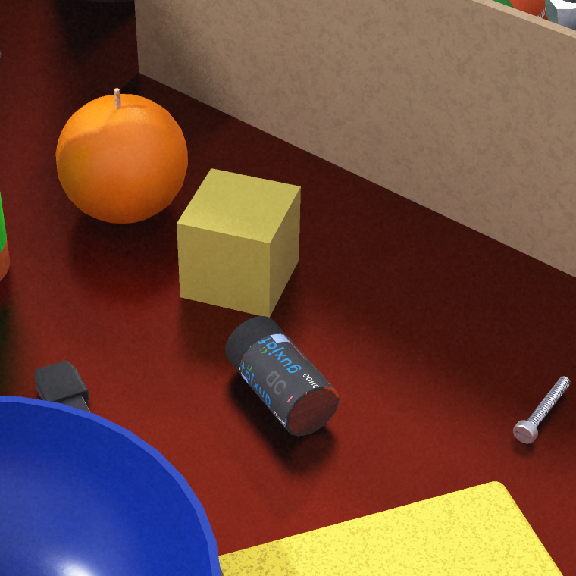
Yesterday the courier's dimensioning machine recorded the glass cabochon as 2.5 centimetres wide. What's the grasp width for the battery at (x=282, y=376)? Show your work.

Distance: about 58.7 cm
Edges: (257, 395), (304, 356)
Size in pixels = sqrt((304 - 257)^2 + (395 - 356)^2) = 61 px
Focal length: about 1420 px
Physical size = distance * size in pixels / focal length = 58.7 * 61 / 1420 = 2.5 cm
